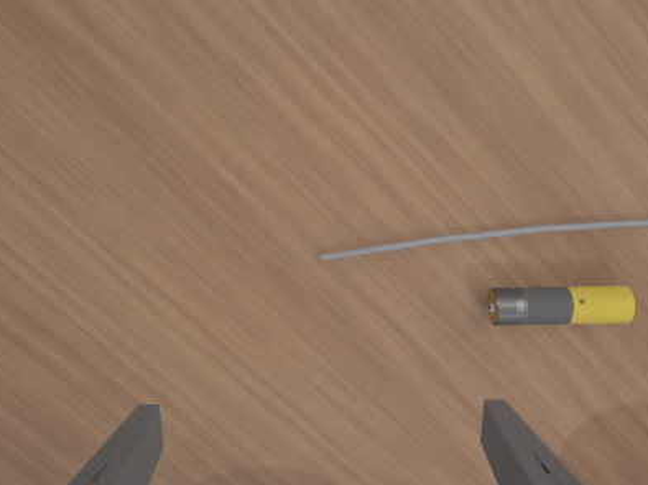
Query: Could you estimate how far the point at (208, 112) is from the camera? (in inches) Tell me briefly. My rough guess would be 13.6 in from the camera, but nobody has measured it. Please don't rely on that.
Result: The camera is 10.2 in from the point at (208, 112).
